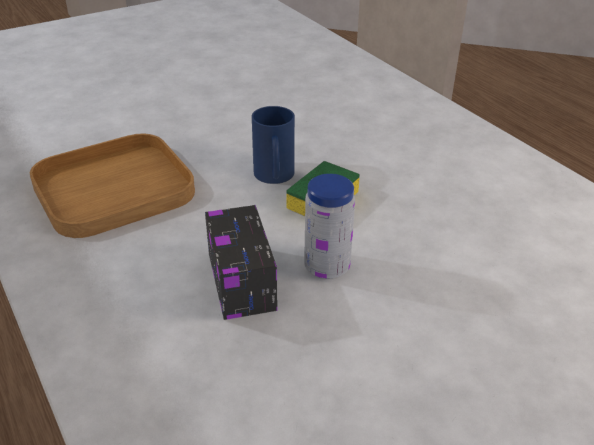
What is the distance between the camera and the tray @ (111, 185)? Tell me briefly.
Roughly 108.2 cm.
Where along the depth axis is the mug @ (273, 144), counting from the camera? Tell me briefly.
Looks like 102.1 cm.
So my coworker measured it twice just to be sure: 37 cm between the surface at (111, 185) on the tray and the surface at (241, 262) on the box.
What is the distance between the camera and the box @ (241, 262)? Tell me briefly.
It's 82 cm away.
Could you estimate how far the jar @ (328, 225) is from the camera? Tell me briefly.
It's 84.9 cm away.
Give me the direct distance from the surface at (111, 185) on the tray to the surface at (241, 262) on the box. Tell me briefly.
The stated value is 37 cm.
